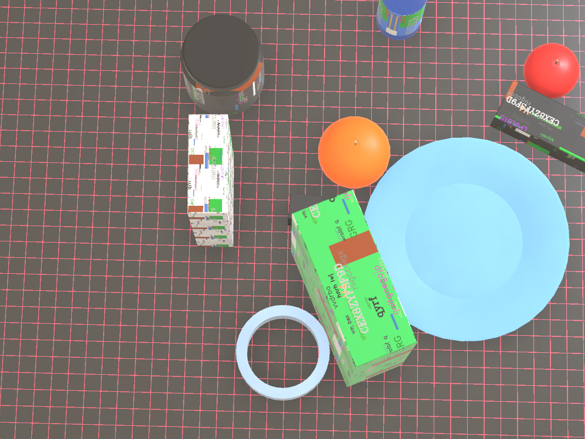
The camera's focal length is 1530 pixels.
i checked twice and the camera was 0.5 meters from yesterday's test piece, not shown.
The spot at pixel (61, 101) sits 1.68 meters from the camera.
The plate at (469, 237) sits 1.65 meters from the camera.
